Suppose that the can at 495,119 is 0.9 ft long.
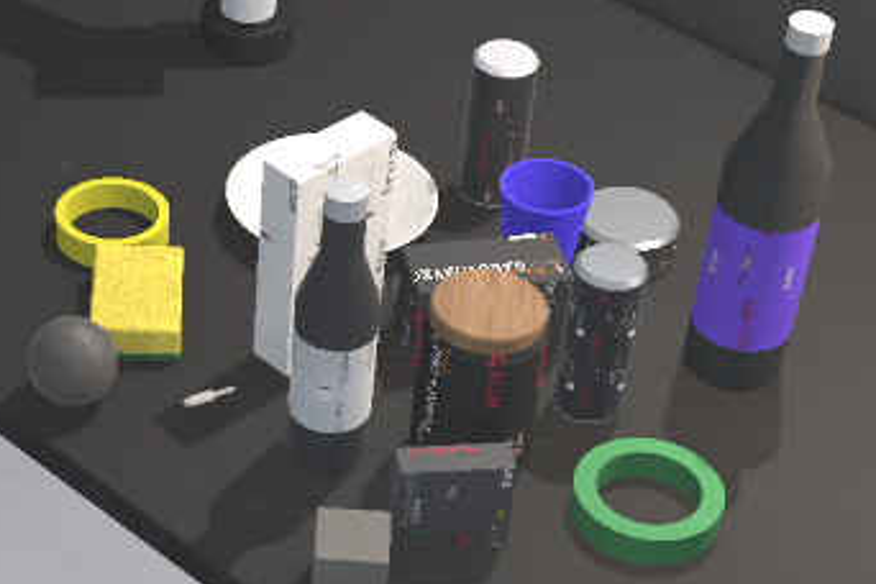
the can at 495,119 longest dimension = 0.9 ft.
